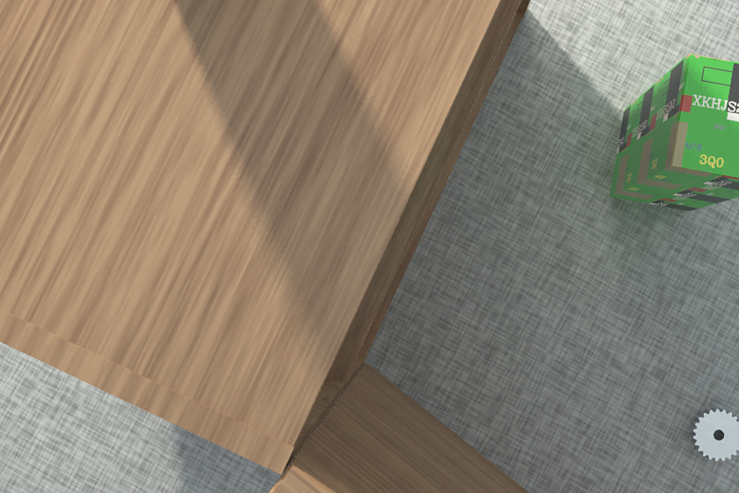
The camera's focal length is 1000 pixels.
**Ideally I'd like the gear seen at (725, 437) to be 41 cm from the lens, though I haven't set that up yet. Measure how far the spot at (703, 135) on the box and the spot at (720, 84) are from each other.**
Straight line: 3.4 cm.

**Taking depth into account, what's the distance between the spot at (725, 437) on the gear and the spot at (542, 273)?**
That's roughly 19.1 cm.

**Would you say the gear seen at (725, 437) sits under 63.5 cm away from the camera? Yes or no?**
no

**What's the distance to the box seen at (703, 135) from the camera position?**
Approximately 60.4 cm.

